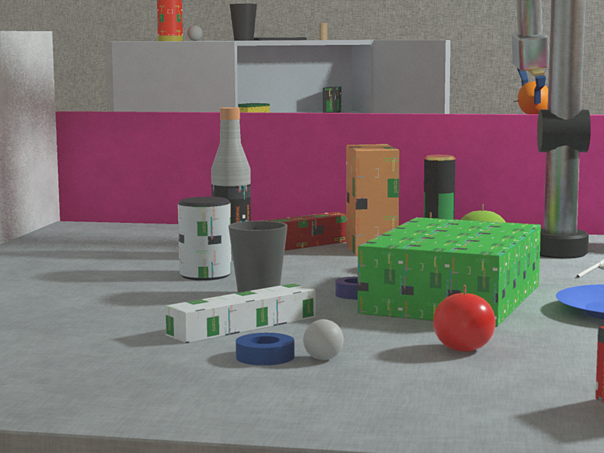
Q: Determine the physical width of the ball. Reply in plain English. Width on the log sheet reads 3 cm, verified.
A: Measured across, the ball comes to 3 cm.
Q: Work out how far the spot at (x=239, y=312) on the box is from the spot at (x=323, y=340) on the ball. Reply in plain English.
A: The Euclidean distance from the spot at (x=239, y=312) on the box to the spot at (x=323, y=340) on the ball measures 11.8 cm.
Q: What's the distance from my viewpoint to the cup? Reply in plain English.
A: The cup sits 107.1 cm from the camera.
